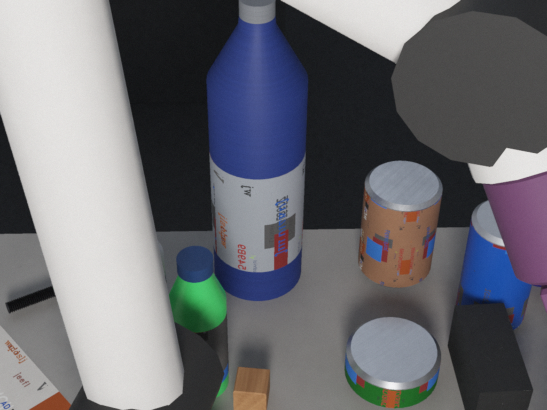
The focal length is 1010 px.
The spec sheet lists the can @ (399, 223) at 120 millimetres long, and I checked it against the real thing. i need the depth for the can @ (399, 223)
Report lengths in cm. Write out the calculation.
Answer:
Physical size = 12.0 cm (given)
Opposite edges: (388, 286), (407, 161)
Size in pixels = √((407 - 388)² + (286 - 161)²) = 126 px
Distance = focal length × physical size / size in pixels = 1010 × 12.0 / 126 = 96.2 cm
